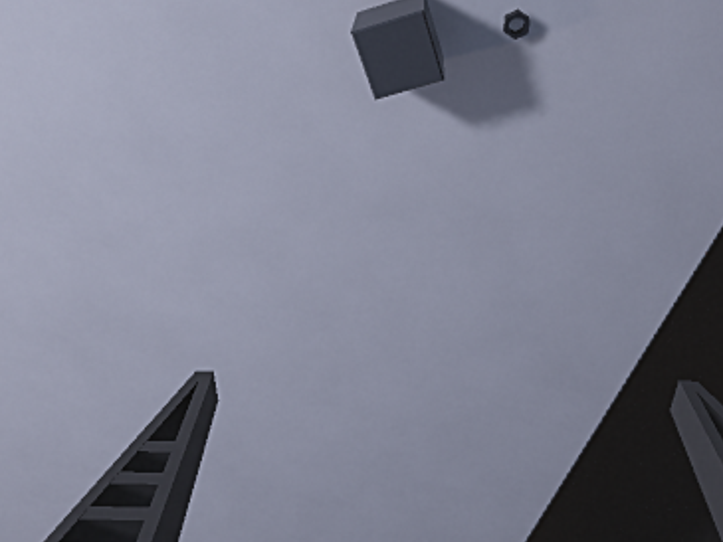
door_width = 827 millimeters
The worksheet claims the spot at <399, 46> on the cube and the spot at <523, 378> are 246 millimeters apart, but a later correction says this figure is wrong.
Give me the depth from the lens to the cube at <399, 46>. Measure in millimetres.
330

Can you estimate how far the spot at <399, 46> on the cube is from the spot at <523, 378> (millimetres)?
278

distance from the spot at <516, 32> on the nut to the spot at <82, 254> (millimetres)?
317

